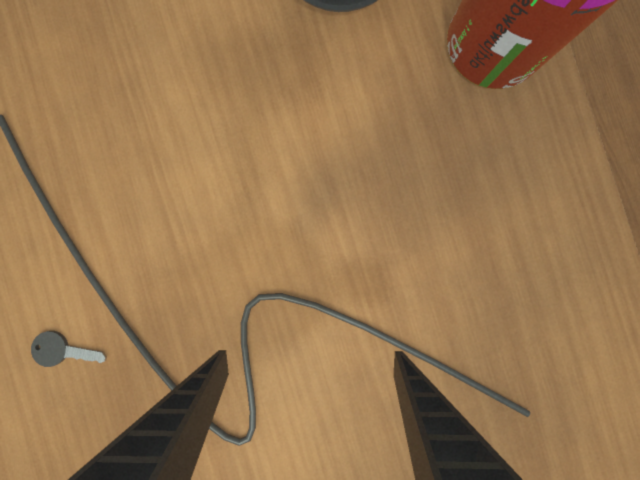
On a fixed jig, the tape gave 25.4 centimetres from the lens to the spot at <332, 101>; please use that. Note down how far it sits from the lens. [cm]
25.4cm.
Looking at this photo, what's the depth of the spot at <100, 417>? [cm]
Approx. 25.4cm.
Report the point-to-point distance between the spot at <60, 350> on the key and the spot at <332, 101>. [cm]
Approx. 25.3cm.
